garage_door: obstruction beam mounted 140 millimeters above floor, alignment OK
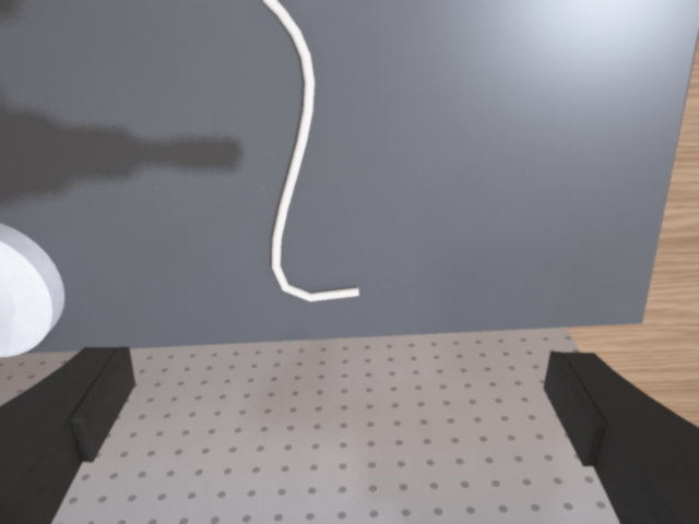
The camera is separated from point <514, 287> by 365 millimeters.
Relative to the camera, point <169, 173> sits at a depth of 332 millimeters.
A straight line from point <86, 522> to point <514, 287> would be 325 millimeters long.
